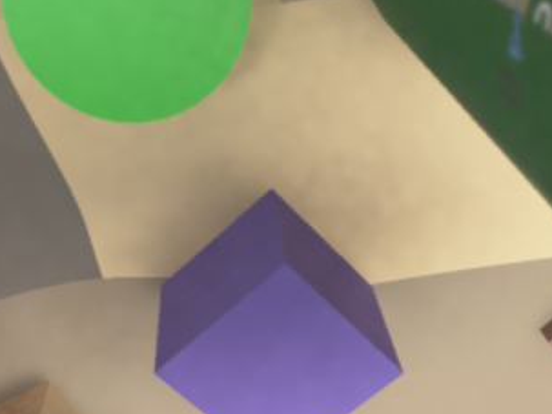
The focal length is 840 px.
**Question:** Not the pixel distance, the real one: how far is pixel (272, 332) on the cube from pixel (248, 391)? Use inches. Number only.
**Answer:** 0.5

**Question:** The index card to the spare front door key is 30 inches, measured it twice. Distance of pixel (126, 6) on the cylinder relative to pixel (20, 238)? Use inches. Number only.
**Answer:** 2.3

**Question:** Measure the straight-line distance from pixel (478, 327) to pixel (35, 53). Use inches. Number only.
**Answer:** 4.2

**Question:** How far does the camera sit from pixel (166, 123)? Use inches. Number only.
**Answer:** 6.1

